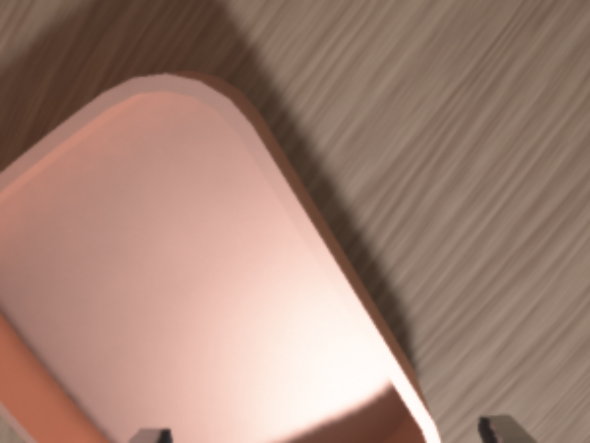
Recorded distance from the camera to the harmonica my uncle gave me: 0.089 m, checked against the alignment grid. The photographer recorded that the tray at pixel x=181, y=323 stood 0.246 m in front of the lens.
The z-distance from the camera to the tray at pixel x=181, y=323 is 0.246 m.
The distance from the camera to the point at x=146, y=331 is 0.247 m.
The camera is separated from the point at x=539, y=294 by 0.25 m.
